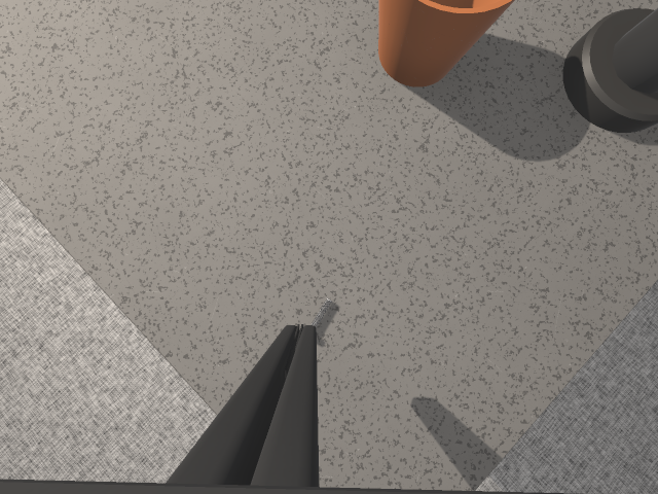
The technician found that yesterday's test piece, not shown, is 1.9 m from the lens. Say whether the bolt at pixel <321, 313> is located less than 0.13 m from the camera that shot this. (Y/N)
N.
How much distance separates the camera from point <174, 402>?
1.066 m.
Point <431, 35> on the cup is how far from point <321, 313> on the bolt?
0.187 m.
